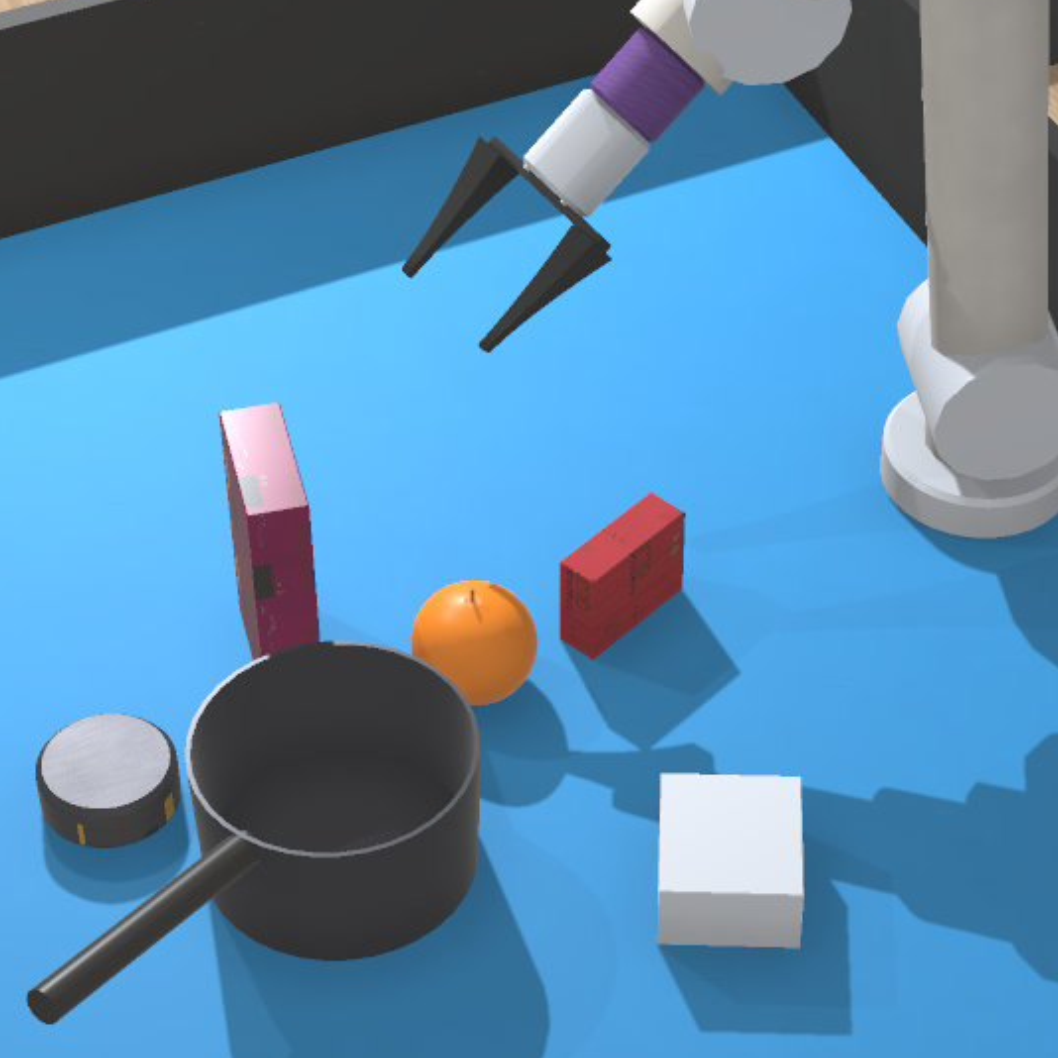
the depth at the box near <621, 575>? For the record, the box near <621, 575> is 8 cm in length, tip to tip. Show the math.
Actual size = 8.0 cm (from the question)
Edges: (559, 624), (685, 524)
Apparent size = √((685 - 559)² + (624 - 524)²) = 161 px
Focal length ≈ 3160 px
Distance = focal length × actual size / apparent size = 3160 × 8.0 / 161 = 157.0 cm
